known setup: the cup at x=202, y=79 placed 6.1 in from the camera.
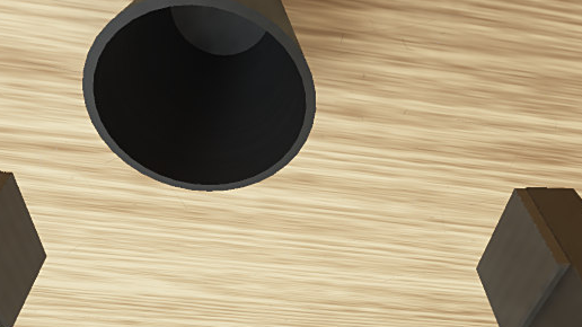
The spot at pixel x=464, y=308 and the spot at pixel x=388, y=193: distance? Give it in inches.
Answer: 4.3
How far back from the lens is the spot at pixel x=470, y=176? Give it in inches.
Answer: 8.3
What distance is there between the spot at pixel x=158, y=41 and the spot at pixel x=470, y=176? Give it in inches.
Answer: 5.6
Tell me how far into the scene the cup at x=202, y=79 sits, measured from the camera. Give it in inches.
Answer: 6.1
